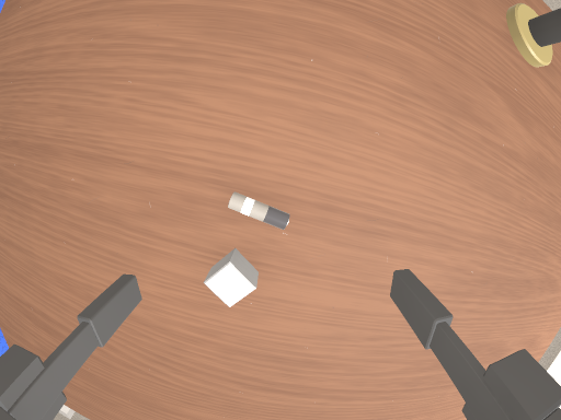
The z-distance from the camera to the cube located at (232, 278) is 198 millimetres.
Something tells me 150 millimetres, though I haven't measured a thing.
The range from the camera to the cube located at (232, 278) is 198 millimetres.
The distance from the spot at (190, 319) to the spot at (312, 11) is 325 millimetres.
